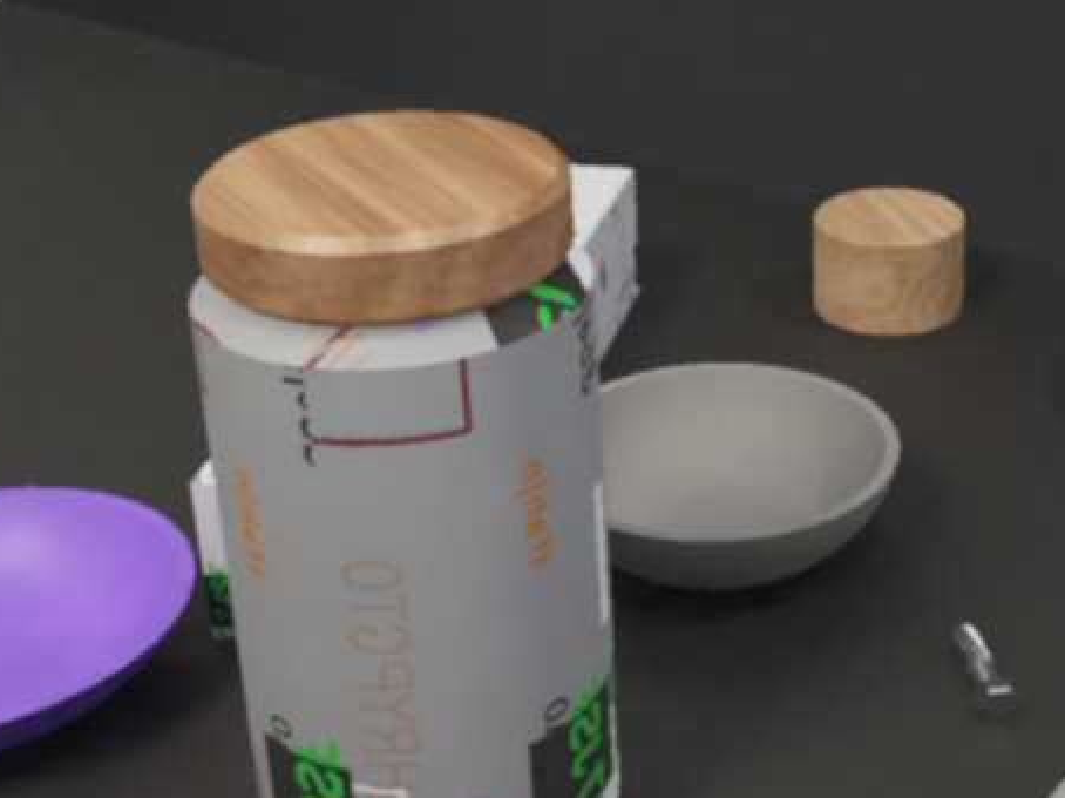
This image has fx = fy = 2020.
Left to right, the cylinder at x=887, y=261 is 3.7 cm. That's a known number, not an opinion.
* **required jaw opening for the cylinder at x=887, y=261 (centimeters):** 3.7
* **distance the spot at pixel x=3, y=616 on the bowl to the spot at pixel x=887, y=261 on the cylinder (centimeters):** 21.8
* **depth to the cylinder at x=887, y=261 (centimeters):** 49.7
